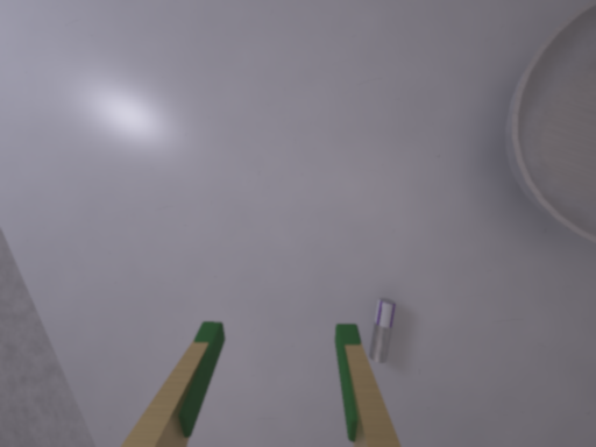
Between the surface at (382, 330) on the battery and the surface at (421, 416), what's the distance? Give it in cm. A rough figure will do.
9 centimeters

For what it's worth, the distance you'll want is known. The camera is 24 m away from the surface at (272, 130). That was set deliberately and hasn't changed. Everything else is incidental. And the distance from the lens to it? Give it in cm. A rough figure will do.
That 24 m doesn't fit this picture. I'd estimate 24 centimeters.

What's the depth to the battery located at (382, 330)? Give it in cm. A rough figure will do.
21 centimeters

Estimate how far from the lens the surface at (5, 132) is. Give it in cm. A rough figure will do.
29 centimeters

